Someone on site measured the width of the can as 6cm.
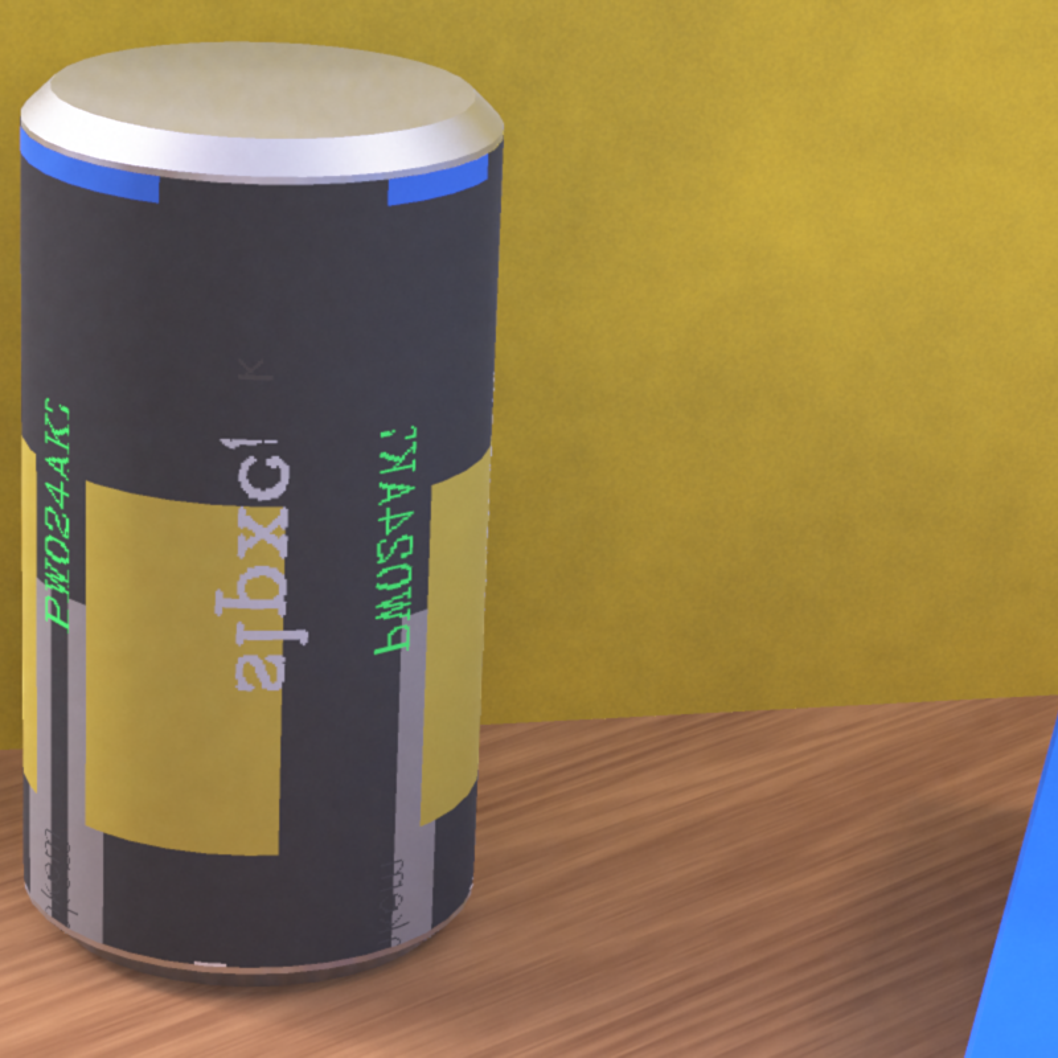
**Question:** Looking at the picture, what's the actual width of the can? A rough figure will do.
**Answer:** 6cm

